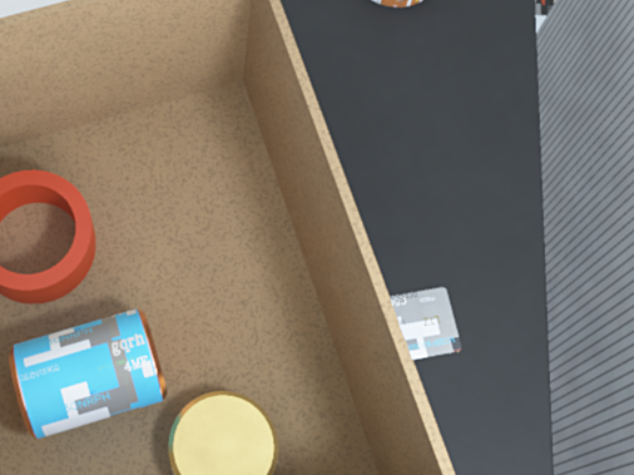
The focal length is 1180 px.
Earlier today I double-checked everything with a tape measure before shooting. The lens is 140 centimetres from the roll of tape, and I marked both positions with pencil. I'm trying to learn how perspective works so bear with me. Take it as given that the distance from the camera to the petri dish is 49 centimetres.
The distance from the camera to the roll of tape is 140 centimetres.
